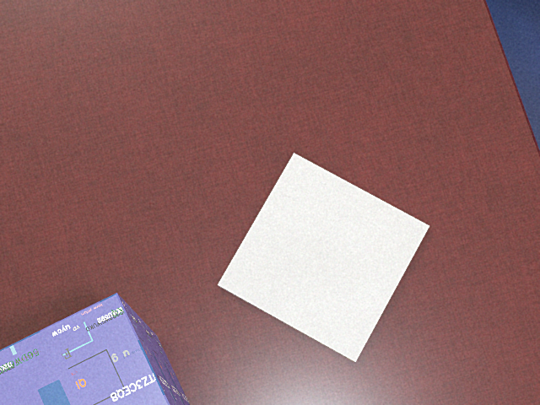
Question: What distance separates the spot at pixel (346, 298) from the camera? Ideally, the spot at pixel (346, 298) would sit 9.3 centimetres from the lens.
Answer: 68.4 centimetres

